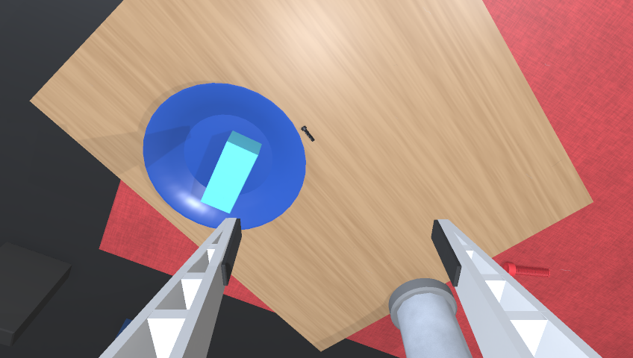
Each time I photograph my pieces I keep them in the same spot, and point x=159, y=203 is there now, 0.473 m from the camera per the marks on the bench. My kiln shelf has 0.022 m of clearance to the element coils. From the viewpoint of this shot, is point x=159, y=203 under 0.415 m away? no
